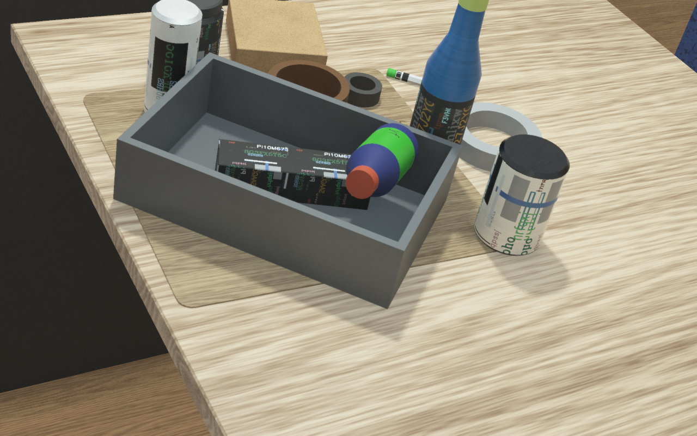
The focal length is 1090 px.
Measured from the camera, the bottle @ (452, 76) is 1.131 m away.
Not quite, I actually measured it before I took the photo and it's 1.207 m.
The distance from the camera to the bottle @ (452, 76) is 1.207 m.
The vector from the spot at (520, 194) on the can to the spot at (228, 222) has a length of 0.313 m.
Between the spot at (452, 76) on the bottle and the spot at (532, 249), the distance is 0.214 m.
